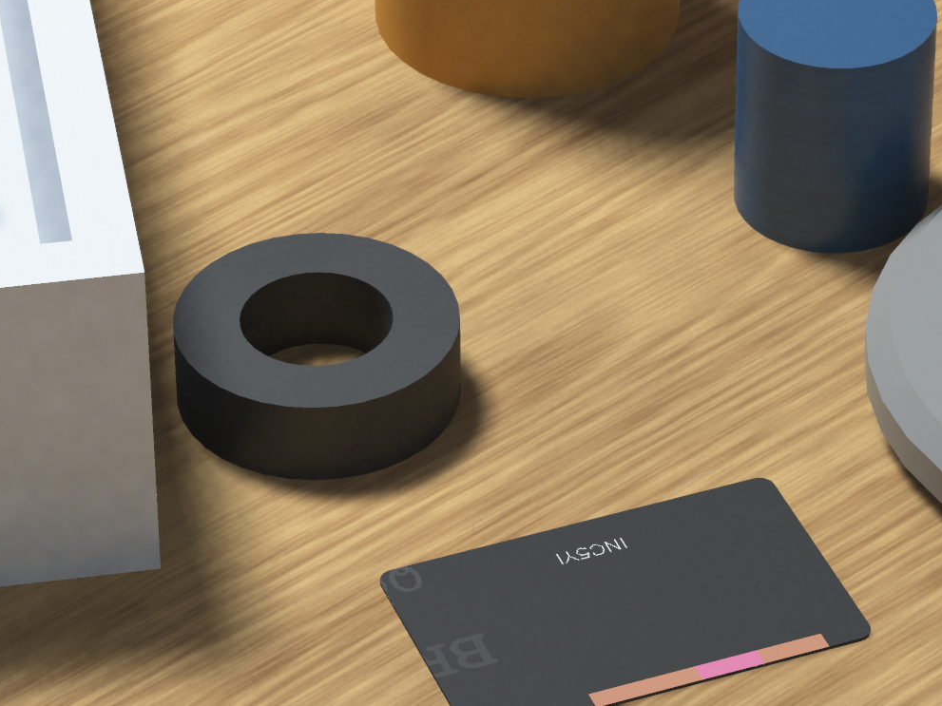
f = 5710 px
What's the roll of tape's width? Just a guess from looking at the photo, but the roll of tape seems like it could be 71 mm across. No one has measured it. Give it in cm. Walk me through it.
Distance from the camera ≈ 117.9 cm
Edges: (175, 360), (460, 352)
Apparent size = √((460 − 175)² + (360 − 352)²) = 285 px
Physical size = distance from the camera × apparent size ÷ focal length = 117.9 × 285 ÷ 5710 = 5.9 cm
